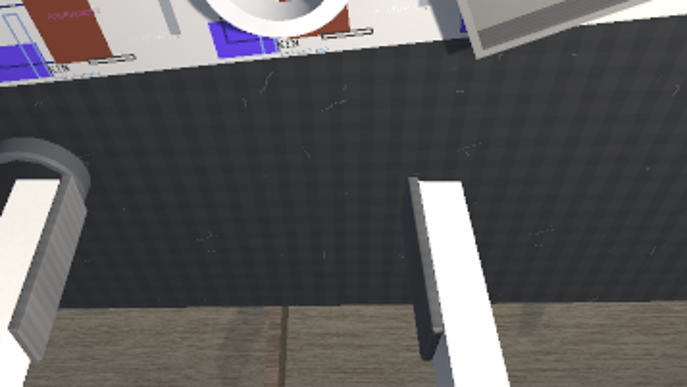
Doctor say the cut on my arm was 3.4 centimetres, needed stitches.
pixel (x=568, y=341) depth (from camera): 259.4 centimetres
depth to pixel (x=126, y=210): 58.2 centimetres
